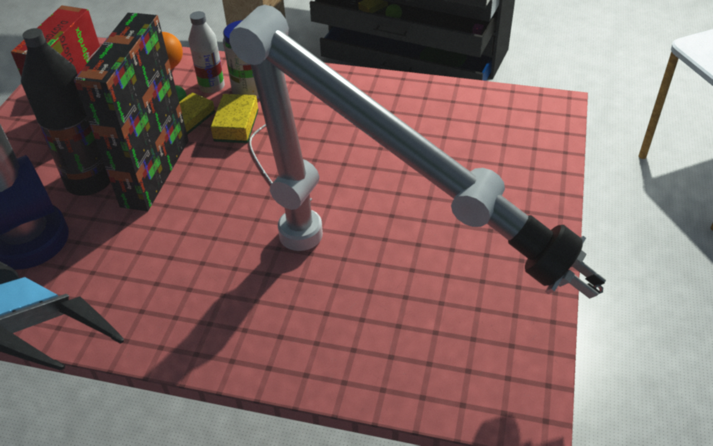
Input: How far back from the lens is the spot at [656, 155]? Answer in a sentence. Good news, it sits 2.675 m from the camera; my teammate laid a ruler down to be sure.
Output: In camera coordinates, the spot at [656, 155] has a depth of 2.675 m.
